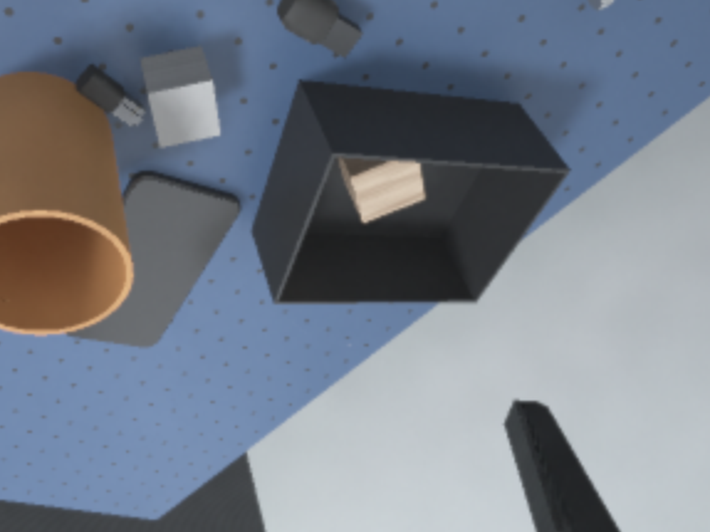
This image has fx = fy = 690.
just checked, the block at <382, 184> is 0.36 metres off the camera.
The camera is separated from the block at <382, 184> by 0.36 metres.
